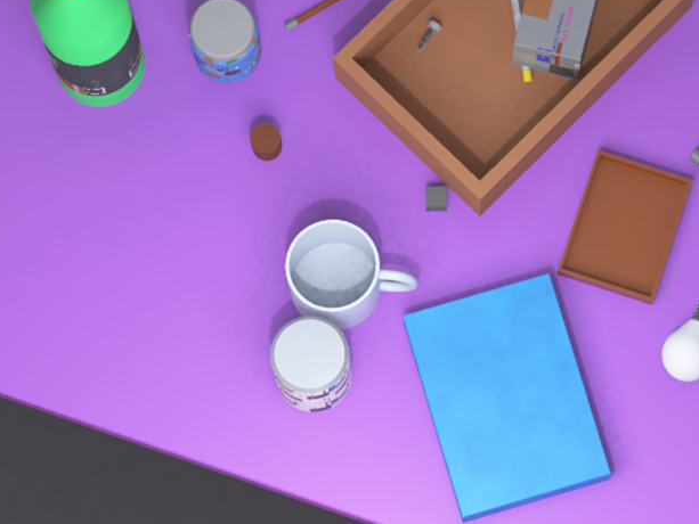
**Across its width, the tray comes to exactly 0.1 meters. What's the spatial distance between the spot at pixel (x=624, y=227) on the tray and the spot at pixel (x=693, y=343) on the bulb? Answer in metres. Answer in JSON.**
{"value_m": 0.15}

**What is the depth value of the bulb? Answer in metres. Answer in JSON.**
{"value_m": 3.76}

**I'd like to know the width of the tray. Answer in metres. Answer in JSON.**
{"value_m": 0.1}

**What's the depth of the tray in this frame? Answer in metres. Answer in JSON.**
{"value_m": 3.84}

